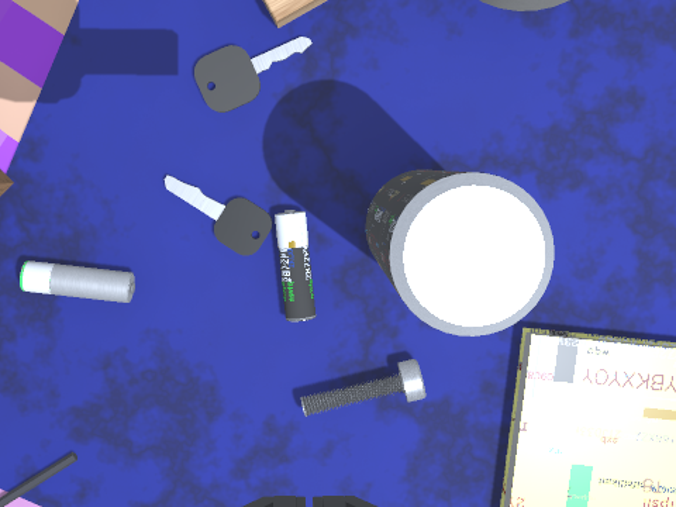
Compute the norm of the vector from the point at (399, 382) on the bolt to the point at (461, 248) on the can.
Roughly 14.2 centimeters.
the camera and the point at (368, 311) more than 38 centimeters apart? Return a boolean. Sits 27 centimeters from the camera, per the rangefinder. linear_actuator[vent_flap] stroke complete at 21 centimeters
False.
